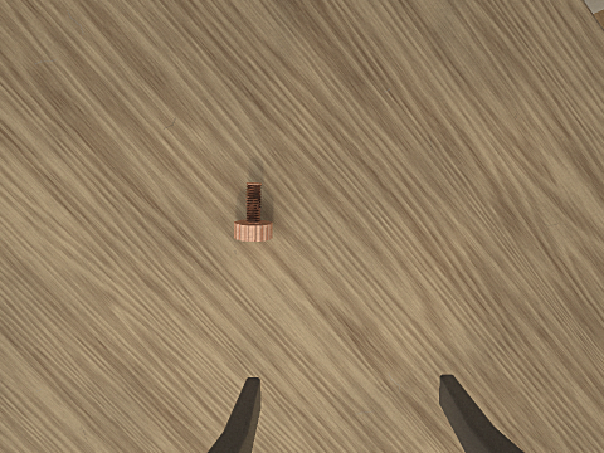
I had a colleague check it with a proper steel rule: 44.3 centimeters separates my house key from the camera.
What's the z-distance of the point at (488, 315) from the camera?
About 25.5 centimeters.

